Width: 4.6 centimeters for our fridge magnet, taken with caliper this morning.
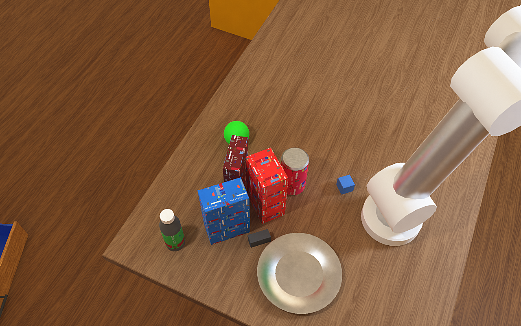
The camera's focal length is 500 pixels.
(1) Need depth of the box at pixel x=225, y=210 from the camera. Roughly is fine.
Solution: Looks like 106 centimeters.
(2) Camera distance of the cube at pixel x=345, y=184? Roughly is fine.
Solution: Its depth is about 123 centimeters.
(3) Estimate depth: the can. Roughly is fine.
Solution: Estimated at 115 centimeters.
